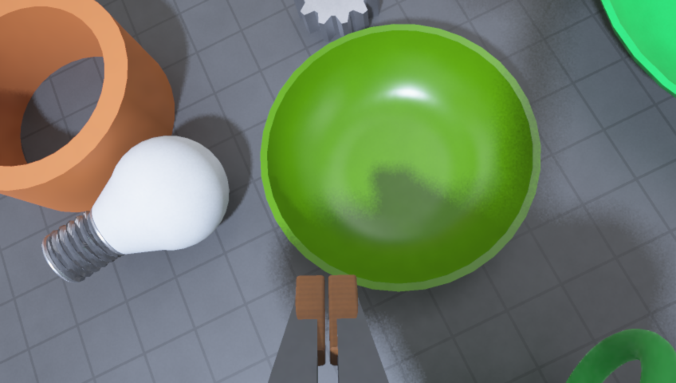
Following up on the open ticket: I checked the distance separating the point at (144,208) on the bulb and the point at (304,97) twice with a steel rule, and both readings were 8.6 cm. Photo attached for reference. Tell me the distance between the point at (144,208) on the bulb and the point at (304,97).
8.6 cm
